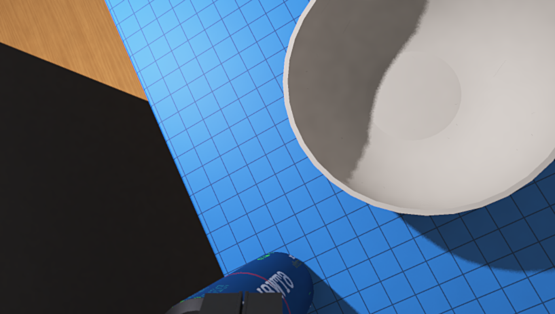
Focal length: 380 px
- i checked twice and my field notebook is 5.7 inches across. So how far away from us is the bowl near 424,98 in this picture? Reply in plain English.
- It's roughly 10.4 inches from the lens.
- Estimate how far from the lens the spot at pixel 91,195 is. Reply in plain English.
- Estimated at 27.4 inches.
